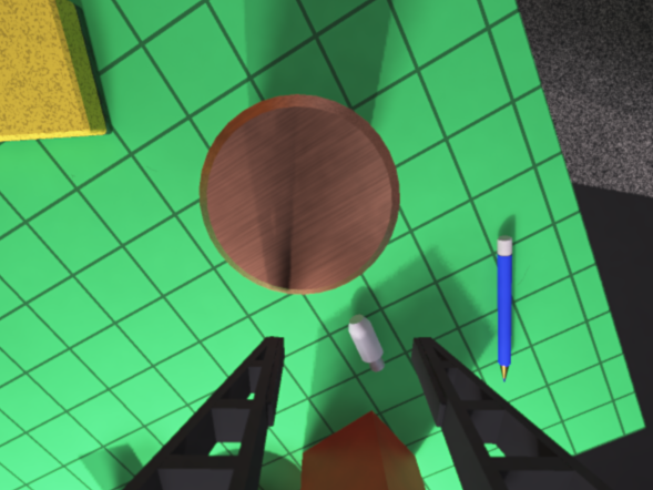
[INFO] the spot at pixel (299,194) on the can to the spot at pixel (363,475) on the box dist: 228 millimetres.
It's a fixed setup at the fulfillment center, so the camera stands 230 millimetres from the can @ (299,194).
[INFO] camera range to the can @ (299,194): 230 millimetres.
